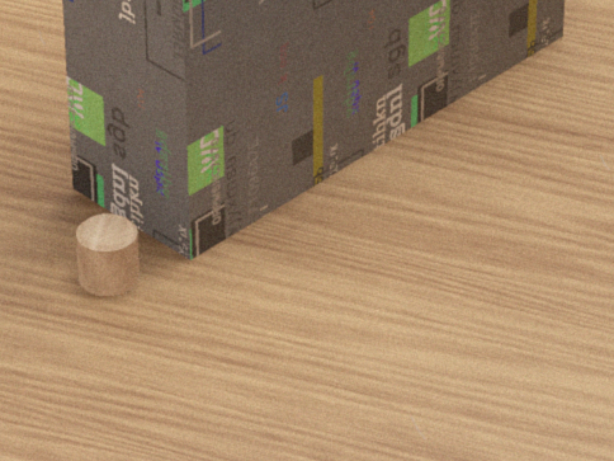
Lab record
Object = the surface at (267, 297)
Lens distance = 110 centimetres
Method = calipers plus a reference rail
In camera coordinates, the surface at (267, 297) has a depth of 110 centimetres.
